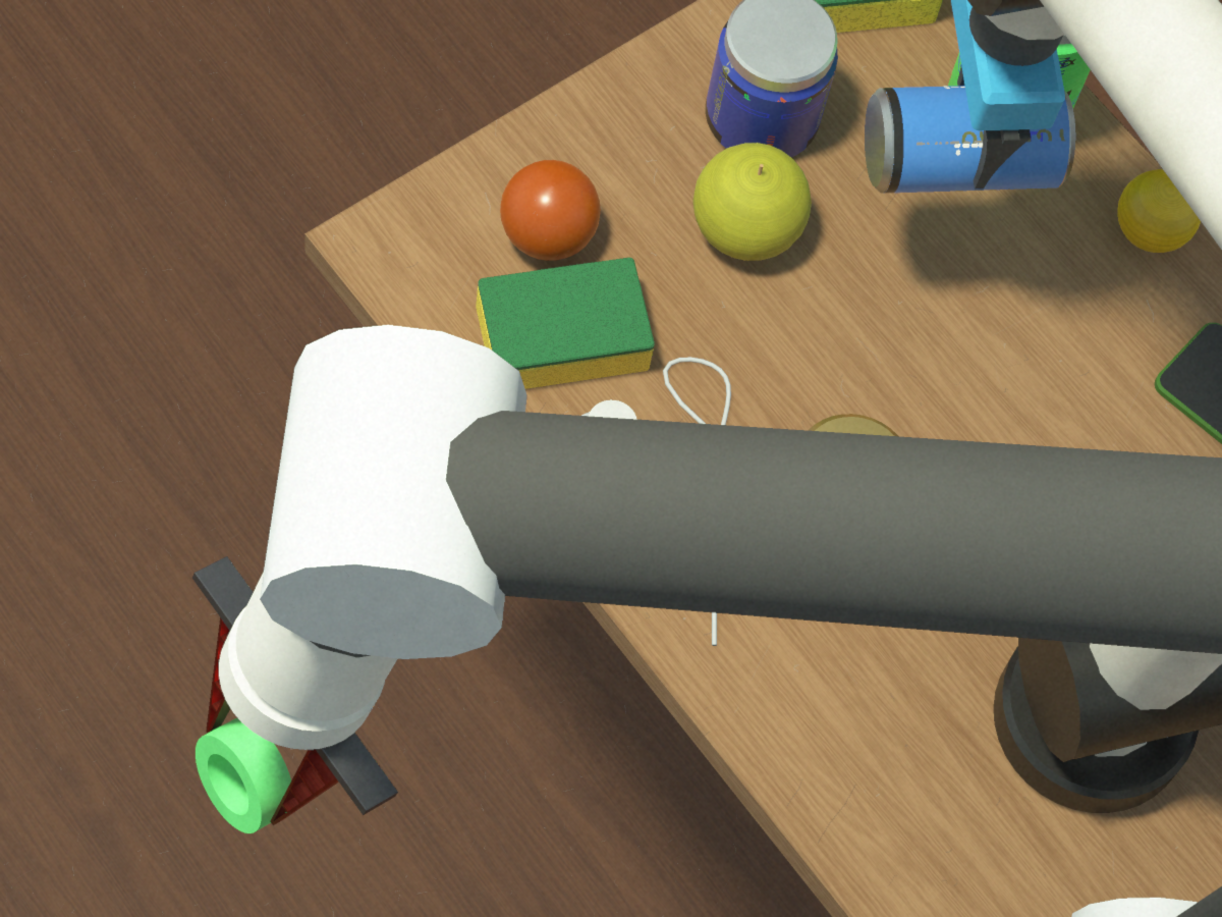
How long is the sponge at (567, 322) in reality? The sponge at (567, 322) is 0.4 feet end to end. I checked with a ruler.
0.4 feet
